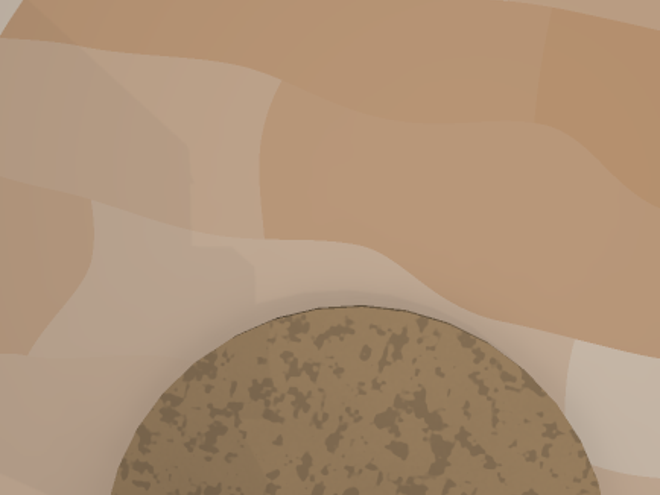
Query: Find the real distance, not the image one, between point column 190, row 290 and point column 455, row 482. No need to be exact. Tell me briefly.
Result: 6 centimetres or so.
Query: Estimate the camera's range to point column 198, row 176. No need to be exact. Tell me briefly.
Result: Somewhere near 13 centimetres.
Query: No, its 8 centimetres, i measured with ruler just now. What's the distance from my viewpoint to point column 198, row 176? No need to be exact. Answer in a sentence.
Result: No need to estimate: it's 8 centimetres.
